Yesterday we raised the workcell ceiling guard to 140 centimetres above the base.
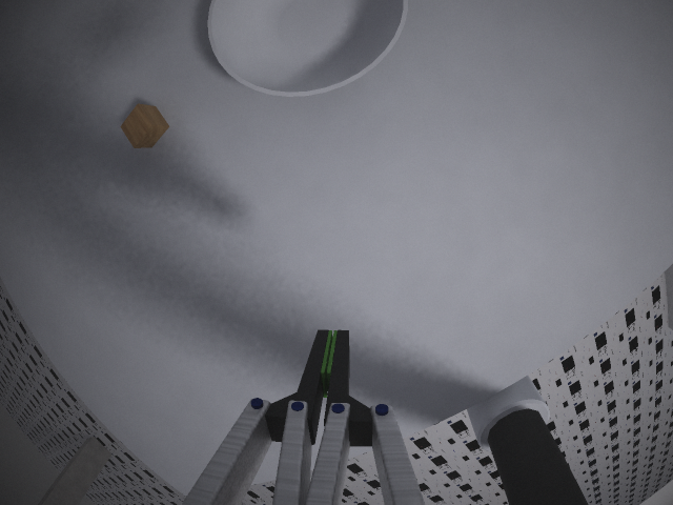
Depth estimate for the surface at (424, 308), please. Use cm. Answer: 26.8
